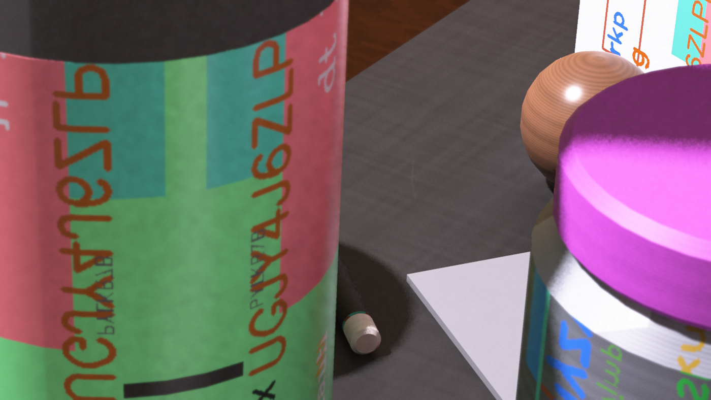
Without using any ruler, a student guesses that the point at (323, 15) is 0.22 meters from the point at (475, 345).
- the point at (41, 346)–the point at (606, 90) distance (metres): 0.1
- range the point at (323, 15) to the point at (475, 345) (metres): 0.2
